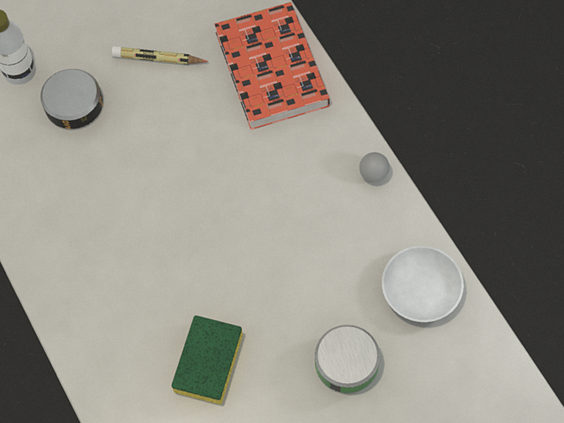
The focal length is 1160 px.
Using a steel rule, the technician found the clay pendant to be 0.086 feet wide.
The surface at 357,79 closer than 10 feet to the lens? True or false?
true

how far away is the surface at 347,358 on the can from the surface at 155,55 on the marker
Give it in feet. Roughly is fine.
2 feet

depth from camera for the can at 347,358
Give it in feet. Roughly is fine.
5 feet

